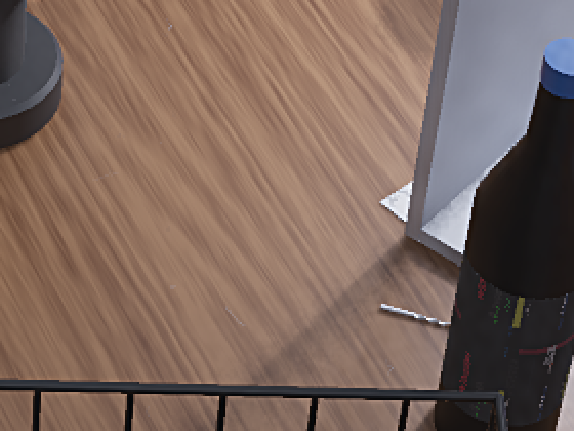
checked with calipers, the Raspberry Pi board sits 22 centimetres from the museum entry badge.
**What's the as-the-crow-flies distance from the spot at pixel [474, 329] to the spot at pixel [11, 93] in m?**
0.39 meters.

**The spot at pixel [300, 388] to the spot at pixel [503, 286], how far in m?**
0.16 meters.

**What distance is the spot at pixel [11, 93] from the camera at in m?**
1.85 meters.

